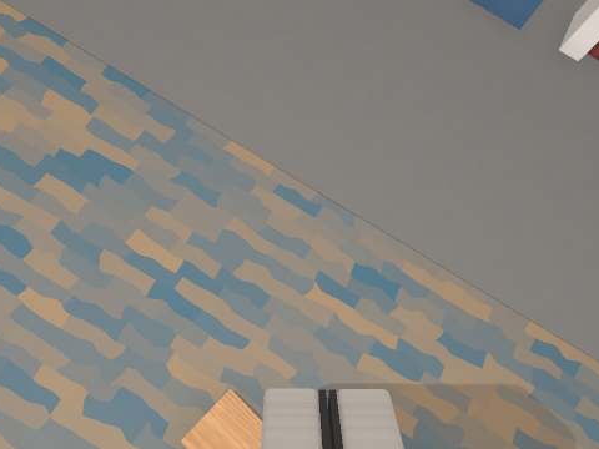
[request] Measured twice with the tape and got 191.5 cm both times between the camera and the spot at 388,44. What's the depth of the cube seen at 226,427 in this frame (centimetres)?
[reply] 42.3
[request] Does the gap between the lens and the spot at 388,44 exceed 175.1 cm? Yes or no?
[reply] Yes
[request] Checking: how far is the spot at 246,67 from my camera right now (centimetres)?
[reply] 176.3
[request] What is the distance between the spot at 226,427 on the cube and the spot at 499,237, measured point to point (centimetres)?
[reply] 145.9
